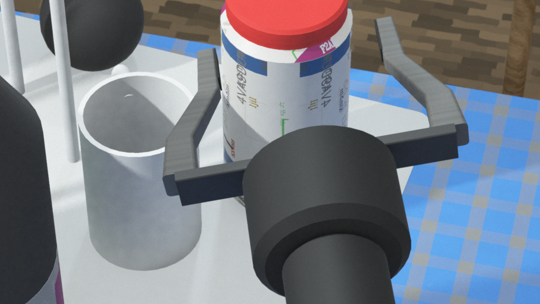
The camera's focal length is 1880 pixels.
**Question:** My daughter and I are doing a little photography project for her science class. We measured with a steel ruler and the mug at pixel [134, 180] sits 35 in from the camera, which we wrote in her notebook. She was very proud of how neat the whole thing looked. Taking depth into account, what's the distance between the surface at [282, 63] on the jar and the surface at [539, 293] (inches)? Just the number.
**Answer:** 7

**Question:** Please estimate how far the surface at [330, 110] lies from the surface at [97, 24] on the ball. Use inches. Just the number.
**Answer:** 6.1

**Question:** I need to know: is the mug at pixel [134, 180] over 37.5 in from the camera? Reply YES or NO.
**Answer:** NO

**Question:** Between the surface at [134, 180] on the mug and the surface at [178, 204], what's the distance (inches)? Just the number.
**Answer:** 1.3

